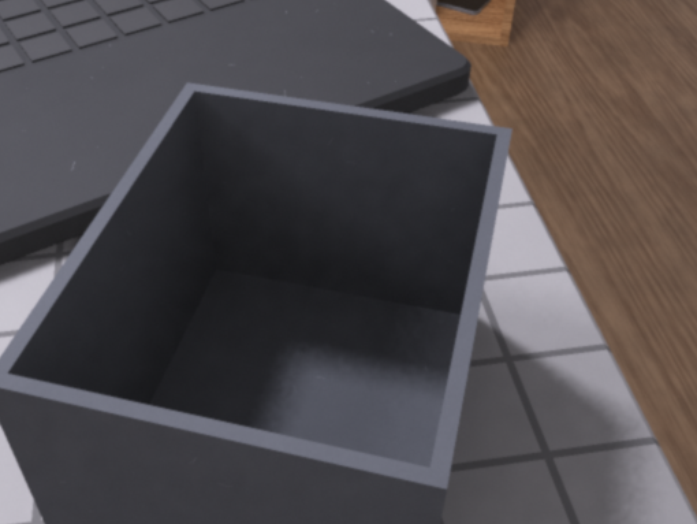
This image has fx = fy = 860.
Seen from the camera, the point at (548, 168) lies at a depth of 1.36 m.
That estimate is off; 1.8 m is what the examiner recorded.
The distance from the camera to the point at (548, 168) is 1.8 m.
